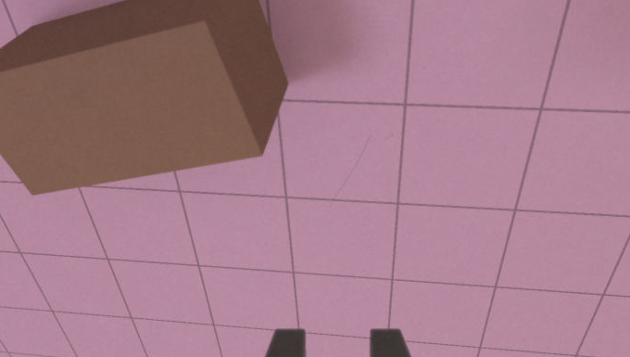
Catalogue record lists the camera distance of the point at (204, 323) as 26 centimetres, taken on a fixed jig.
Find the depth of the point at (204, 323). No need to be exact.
26 centimetres
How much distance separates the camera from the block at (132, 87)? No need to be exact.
Approximately 13 centimetres
